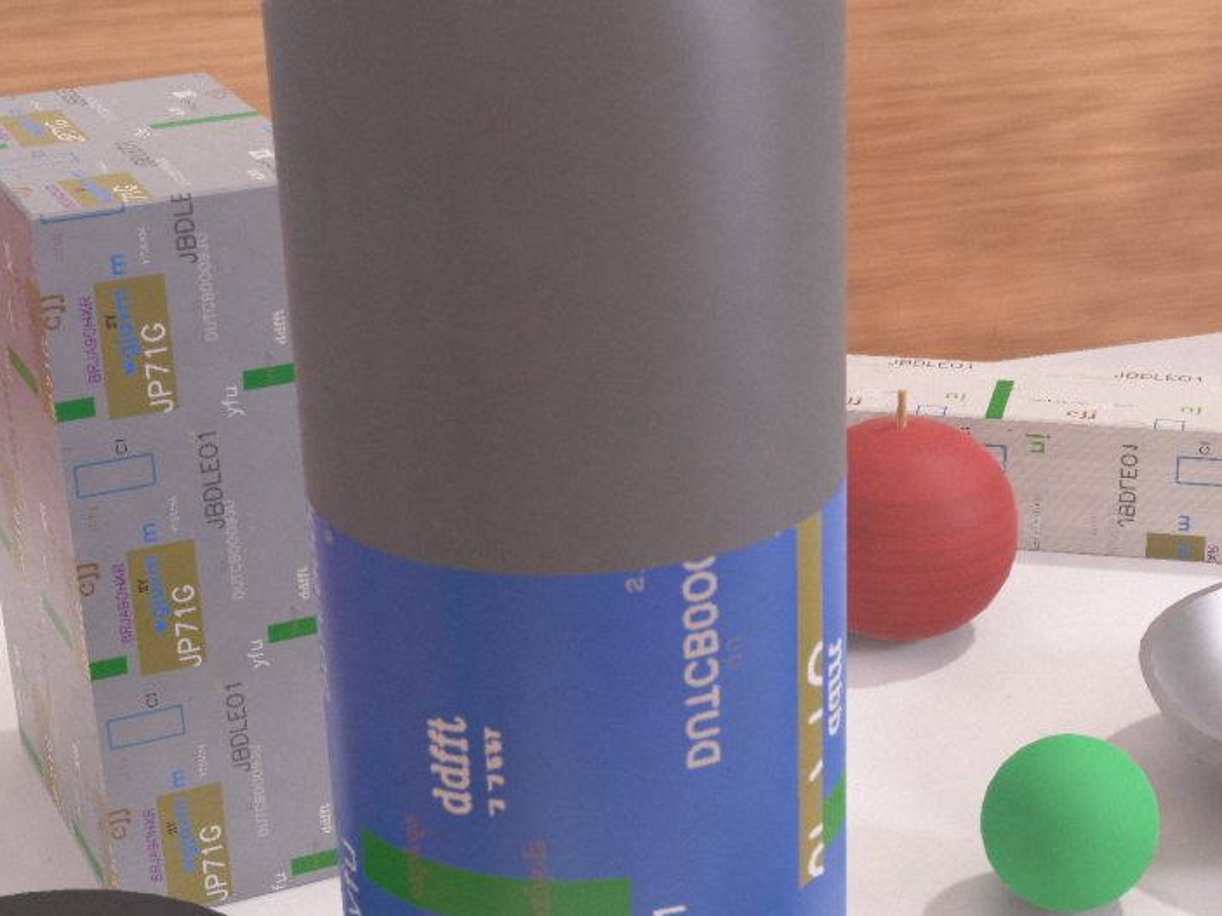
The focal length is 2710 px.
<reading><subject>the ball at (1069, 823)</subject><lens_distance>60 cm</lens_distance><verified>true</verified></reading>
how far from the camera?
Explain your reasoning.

Distance = 60.0 cm, as given
Answer: 60.0 cm
